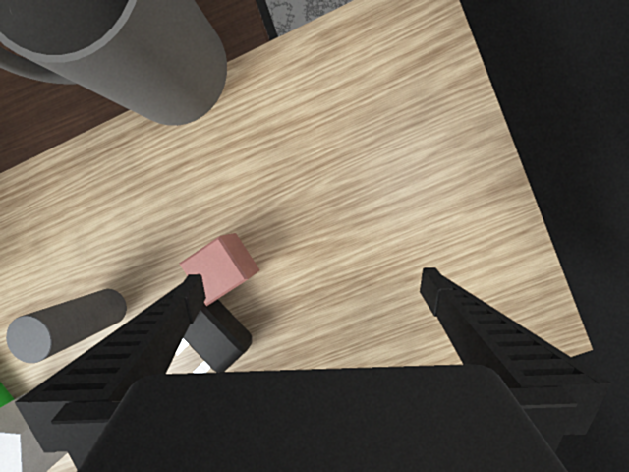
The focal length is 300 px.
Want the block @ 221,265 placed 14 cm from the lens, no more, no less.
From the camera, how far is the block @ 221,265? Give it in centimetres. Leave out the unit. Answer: 18.2
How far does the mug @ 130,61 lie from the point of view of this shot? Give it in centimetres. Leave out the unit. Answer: 13.4
